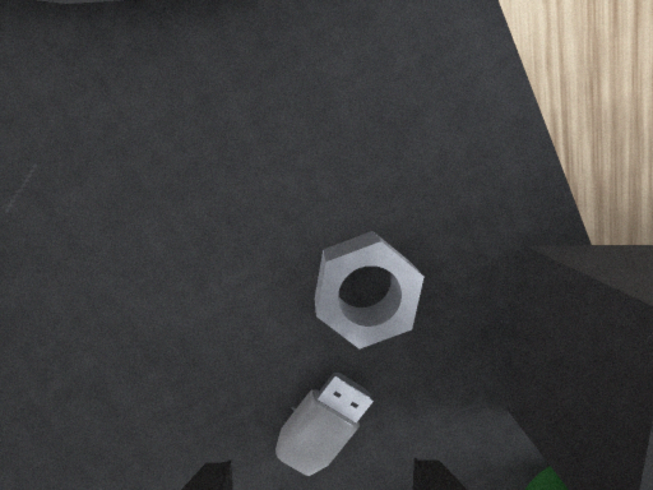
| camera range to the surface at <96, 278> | 4.9 inches |
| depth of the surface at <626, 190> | 5.2 inches |
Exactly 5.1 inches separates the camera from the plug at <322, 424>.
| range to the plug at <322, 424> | 5.1 inches |
